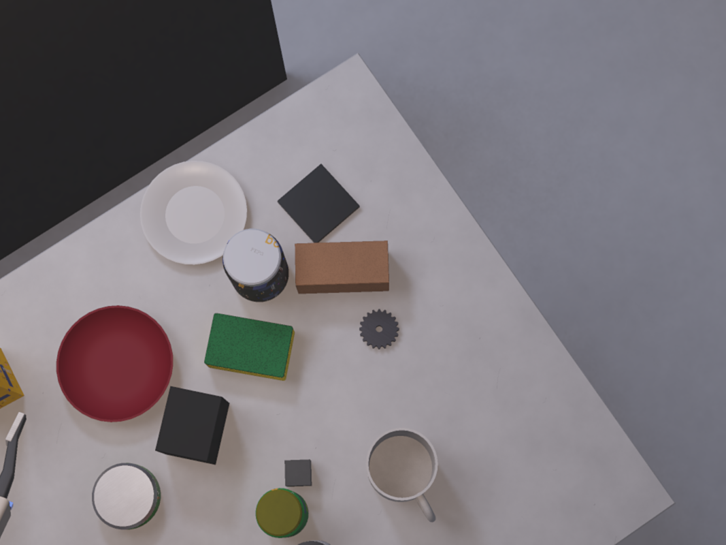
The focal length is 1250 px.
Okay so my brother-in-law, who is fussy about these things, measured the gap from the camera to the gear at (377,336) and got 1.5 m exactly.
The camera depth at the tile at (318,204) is 1.53 m.
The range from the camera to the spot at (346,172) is 1.55 m.
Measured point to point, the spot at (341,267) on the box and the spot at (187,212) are 0.22 m apart.
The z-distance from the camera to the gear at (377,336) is 1.5 m.
